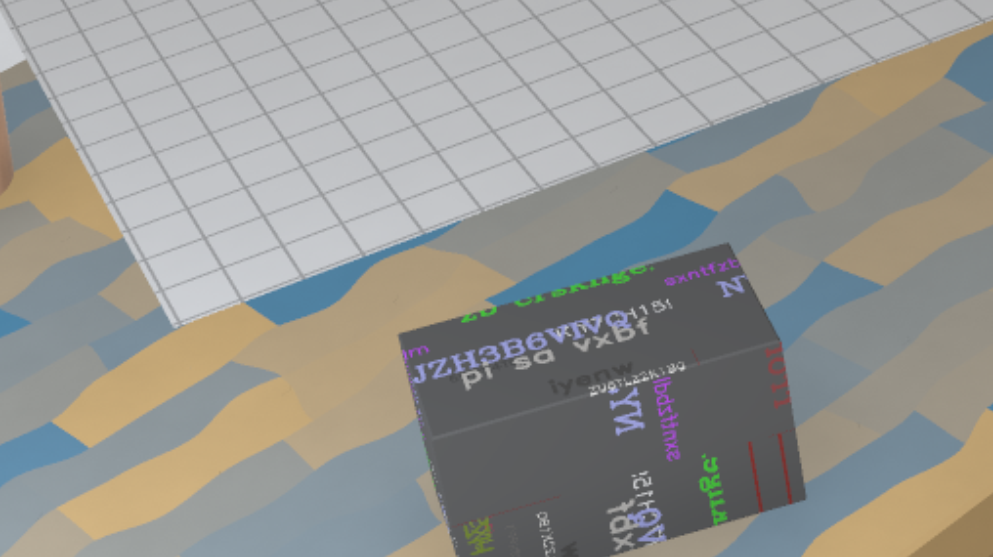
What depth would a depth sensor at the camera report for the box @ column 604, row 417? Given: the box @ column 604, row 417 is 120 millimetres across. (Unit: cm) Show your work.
True size ~ 12.0 cm (given)
Edges: (430, 466), (785, 367)
Size in pixels = sqrt((785 - 430)**2 + (466 - 367)**2) = 369 px
Focal length ~ 2870 px
Distance = focal length * true size / size in pixels = 2870 * 12.0 / 369 = 93.3 cm
